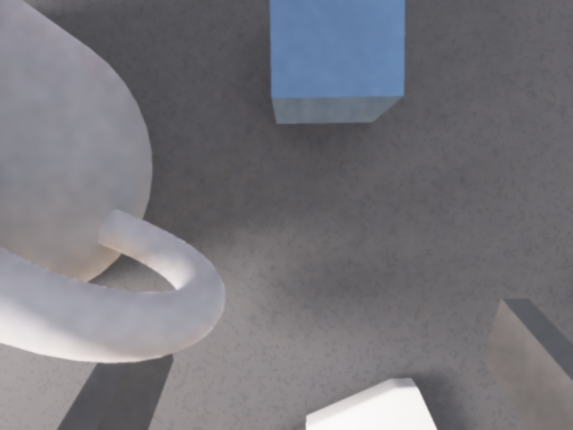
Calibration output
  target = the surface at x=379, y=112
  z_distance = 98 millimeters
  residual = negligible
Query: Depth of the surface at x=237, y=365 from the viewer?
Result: 118 millimeters
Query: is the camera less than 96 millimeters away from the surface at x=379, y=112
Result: no
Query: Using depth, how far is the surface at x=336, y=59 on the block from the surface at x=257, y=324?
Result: 85 millimeters
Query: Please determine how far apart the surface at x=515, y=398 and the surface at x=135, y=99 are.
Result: 137 millimeters
